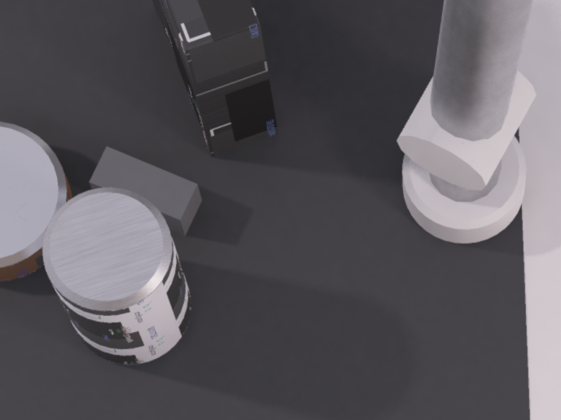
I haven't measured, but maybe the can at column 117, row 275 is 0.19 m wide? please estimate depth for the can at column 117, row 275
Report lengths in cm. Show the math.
Physical size ≈ 6.3 cm
Opposite edges: (60, 299), (175, 253)
Size in pixels = √((175 - 60)² + (299 - 253)²) = 124 px
Focal length ≈ 2630 px
Depth = focal length · physical size / size in pixels = 2630 · 6.3 / 124 = 133.6 cm
